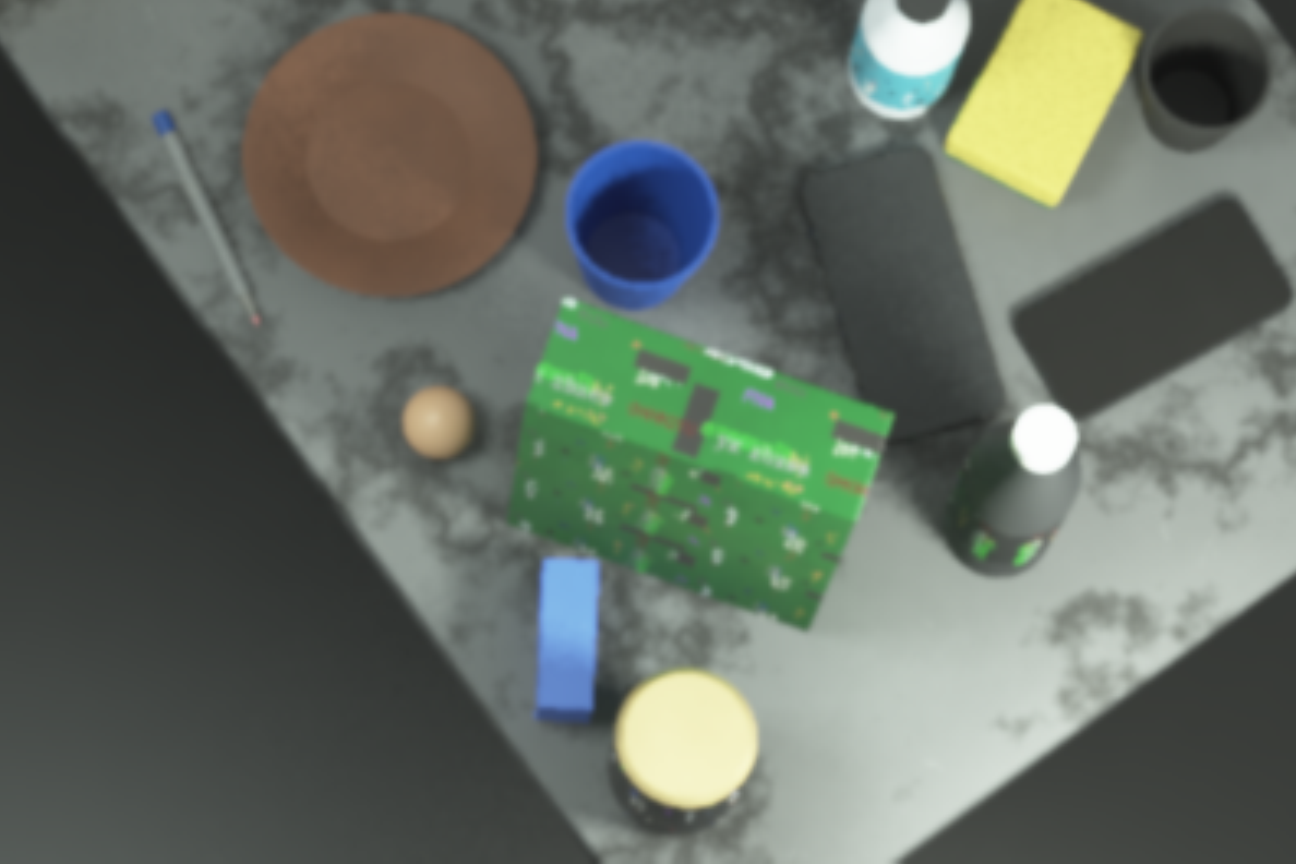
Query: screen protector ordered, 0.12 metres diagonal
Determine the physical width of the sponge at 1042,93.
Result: Width-wise, the sponge at 1042,93 comes in at 0.07 metres.
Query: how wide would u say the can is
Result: The physical width of the can comes out to 0.07 metres.
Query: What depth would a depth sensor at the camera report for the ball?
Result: The depth of the ball is 3.4 metres.
